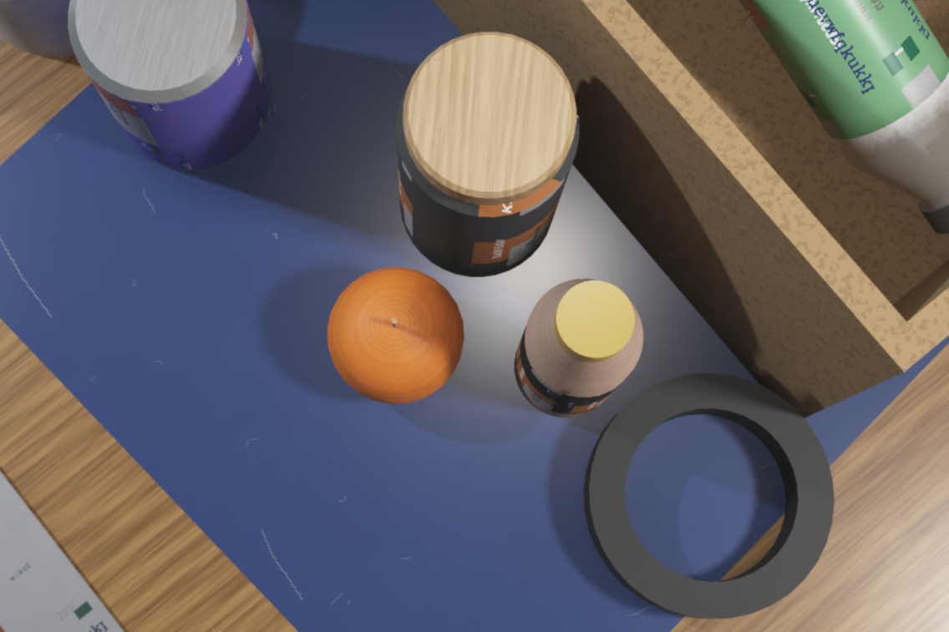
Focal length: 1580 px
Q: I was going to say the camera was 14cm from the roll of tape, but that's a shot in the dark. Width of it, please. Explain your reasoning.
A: Depth ≈ 69.4 cm
Edge pixels: (584, 495), (833, 495)
Size in the image = 833 − 584 = 249 px
Real size = depth × size in the image / focal length = 69.4 × 249 / 1580 = 10.9 cm
